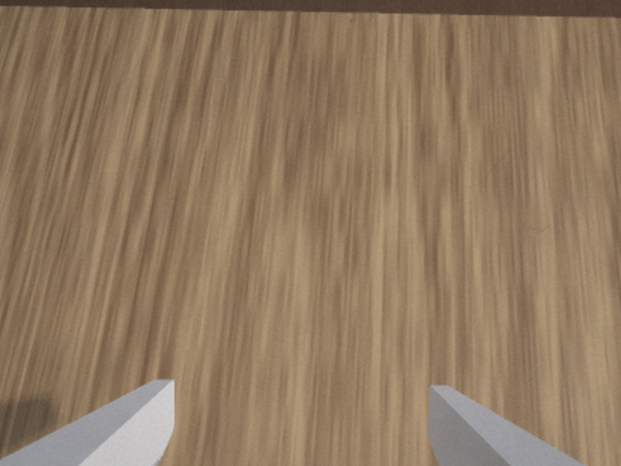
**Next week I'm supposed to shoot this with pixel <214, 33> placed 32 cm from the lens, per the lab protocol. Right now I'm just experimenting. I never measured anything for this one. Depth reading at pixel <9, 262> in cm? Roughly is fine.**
31

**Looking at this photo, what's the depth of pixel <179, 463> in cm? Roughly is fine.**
27

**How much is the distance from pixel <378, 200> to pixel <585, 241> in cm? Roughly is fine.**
11

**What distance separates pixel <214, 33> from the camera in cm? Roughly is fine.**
36

